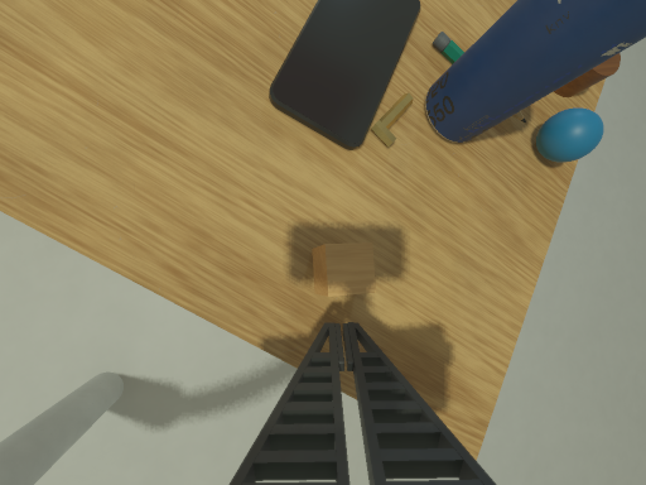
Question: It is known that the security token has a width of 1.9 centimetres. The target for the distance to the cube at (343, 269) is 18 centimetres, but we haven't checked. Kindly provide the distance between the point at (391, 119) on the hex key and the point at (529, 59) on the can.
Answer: Roughly 7.9 centimetres.

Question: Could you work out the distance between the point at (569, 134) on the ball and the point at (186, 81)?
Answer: Roughly 27.6 centimetres.

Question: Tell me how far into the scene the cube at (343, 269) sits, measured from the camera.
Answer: Roughly 15.4 centimetres.

